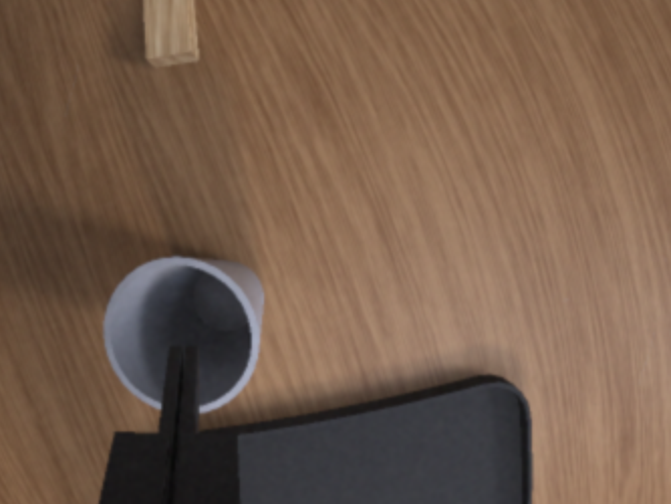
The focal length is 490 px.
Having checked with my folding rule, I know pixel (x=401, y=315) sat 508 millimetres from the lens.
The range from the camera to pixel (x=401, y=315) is 508 millimetres.
